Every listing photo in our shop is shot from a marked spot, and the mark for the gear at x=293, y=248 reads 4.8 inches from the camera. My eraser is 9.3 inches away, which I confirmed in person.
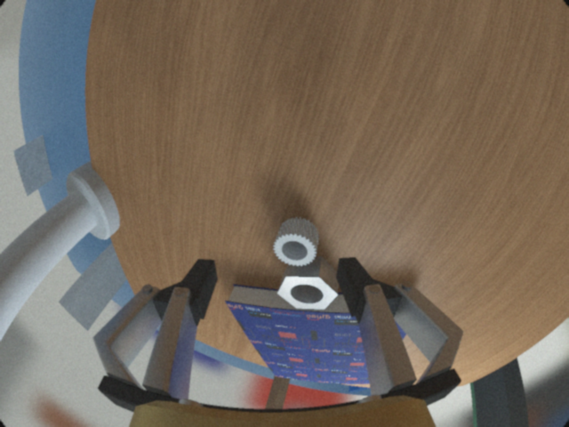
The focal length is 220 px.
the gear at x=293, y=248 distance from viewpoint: 4.8 inches
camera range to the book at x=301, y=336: 6.3 inches
